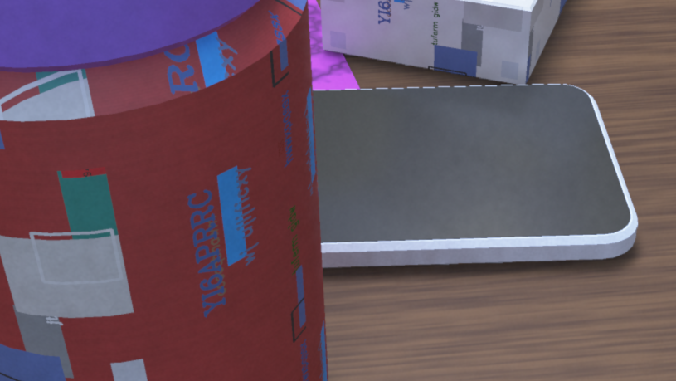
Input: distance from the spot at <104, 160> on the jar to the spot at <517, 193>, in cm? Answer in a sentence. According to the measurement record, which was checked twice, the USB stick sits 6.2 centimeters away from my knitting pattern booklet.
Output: Taking depth into account, the spot at <104, 160> on the jar and the spot at <517, 193> are 15.4 centimeters apart.
